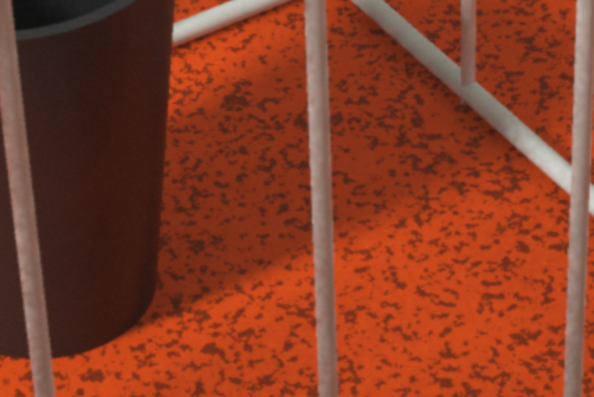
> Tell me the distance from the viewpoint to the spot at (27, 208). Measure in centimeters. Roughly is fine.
Approx. 46 centimeters.
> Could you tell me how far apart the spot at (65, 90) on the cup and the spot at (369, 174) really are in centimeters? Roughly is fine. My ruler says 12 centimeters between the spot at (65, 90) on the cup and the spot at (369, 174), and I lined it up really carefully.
12 centimeters.
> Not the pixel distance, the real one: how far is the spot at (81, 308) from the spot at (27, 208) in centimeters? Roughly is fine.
Approx. 16 centimeters.
